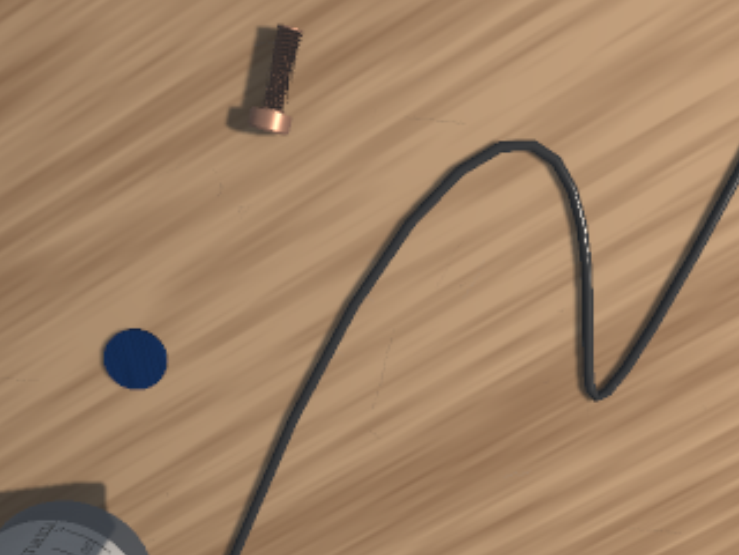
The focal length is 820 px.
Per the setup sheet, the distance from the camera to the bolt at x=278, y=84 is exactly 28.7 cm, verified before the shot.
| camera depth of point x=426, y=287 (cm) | 31.1 |
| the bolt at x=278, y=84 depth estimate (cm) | 28.7 |
